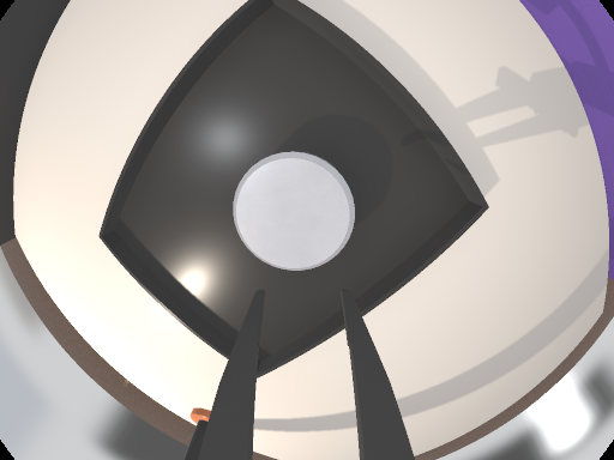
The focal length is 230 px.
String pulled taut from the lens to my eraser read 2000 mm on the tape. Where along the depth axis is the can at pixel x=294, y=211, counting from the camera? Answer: around 151 mm
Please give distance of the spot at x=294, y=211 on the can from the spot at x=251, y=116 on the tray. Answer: around 86 mm
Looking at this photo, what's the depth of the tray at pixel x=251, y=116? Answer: around 164 mm
